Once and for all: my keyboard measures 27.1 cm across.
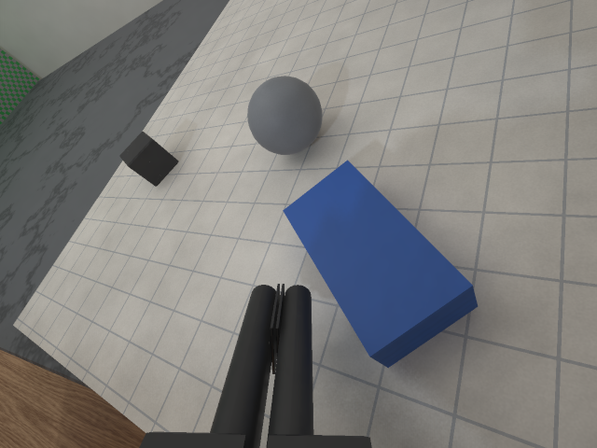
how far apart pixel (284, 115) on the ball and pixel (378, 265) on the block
Around 9.4 cm, point to point.

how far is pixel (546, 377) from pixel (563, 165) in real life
Looks like 7.6 cm.

